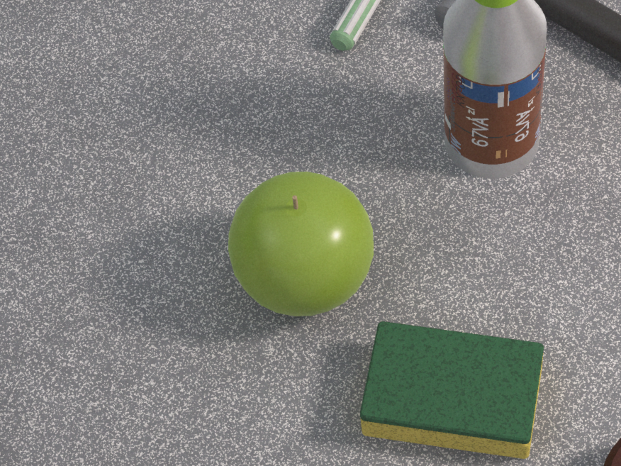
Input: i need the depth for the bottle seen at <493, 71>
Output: ~97.8 cm.
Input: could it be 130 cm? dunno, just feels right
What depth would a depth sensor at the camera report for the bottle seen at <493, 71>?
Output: ~97.8 cm.
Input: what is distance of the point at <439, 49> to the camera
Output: ~112 cm.
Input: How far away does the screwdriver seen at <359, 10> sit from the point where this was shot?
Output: ~111.9 cm.
